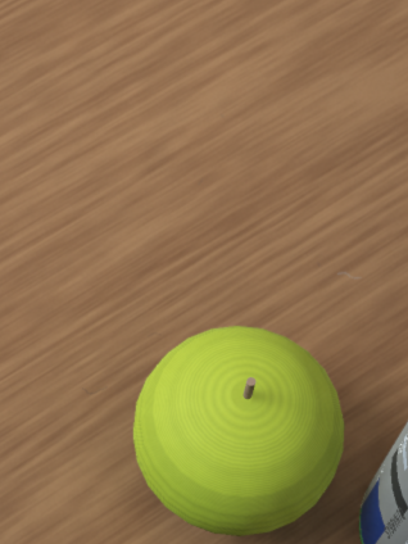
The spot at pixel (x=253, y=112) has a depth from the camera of 47.7 cm.
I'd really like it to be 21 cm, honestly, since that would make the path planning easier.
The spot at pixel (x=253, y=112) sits 47.7 cm from the camera.
